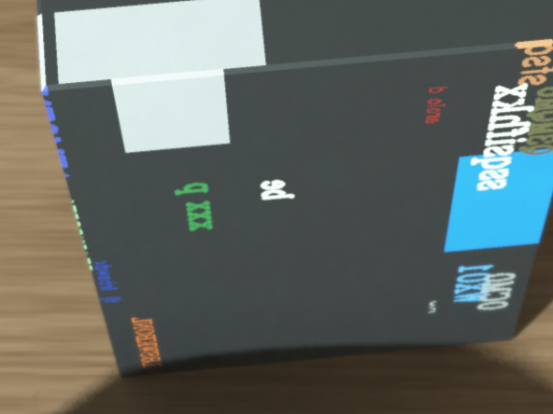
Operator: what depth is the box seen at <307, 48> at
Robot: 0.369 m.
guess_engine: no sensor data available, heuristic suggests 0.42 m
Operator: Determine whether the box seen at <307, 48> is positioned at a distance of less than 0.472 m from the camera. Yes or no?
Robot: Yes.
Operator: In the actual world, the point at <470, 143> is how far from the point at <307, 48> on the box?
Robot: 0.051 m.
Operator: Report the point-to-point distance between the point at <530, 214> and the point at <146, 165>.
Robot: 0.088 m.
